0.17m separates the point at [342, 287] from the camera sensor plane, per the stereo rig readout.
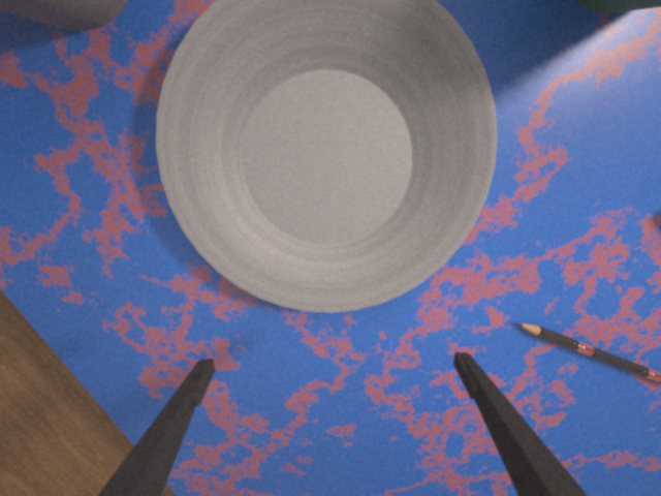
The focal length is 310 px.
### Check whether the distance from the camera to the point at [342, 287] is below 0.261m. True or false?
true

